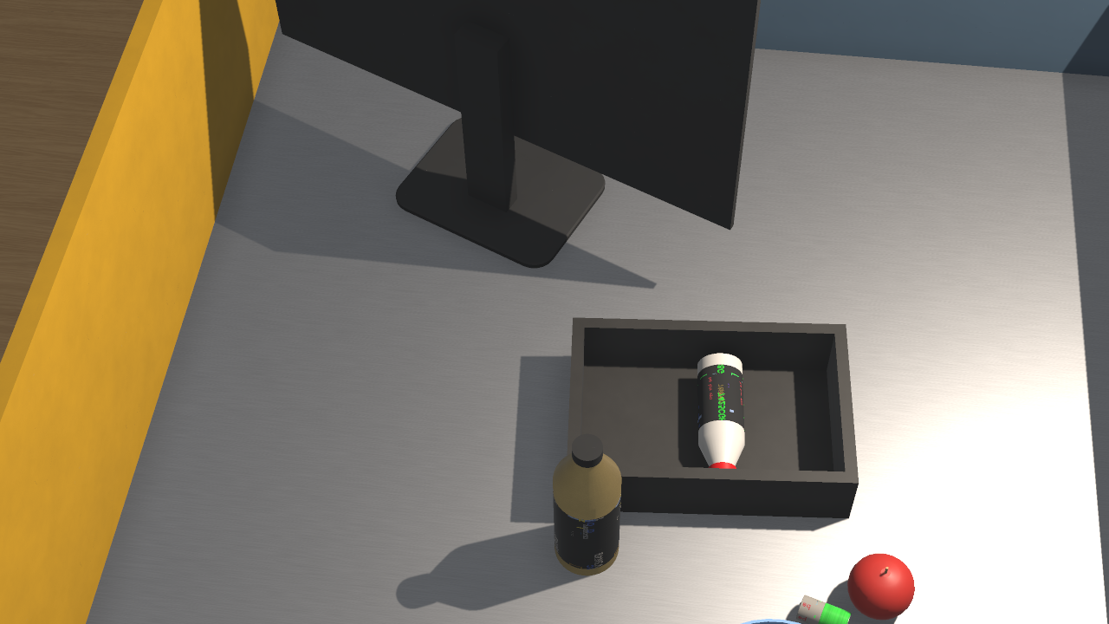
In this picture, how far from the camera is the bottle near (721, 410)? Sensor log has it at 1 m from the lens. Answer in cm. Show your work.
Depth = 100.0 cm (your figure)
There's nothing to calculate: the depth is 100.0 cm.
